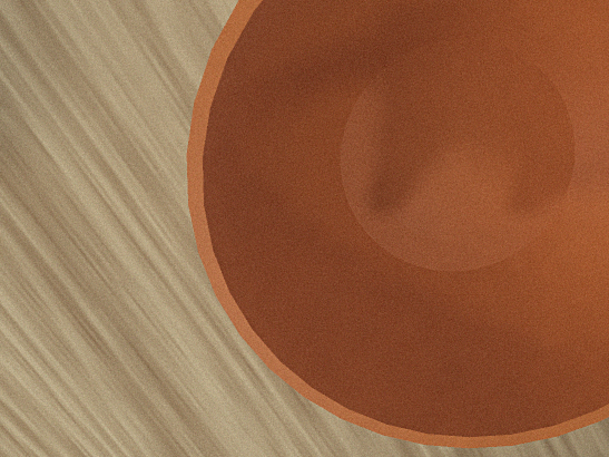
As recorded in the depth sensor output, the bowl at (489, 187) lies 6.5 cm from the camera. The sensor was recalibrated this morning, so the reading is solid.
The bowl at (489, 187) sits 6.5 cm from the camera.
